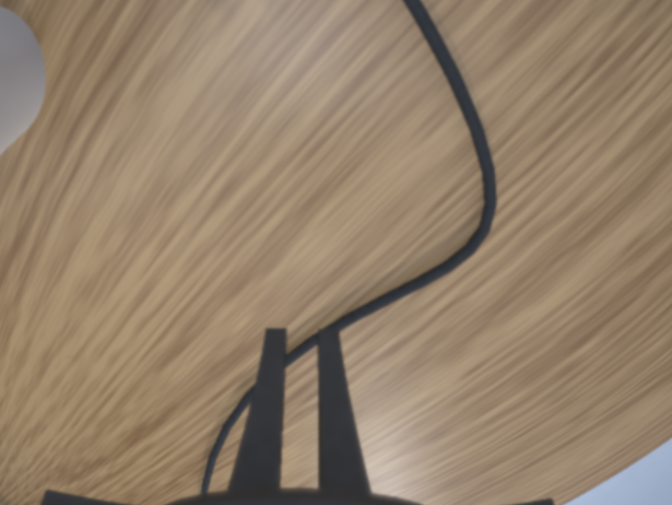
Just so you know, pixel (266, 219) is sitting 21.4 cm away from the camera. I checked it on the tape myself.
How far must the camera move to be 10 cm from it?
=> 11.4 cm
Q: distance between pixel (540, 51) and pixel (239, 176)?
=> about 14.5 cm
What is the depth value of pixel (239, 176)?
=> about 20.1 cm
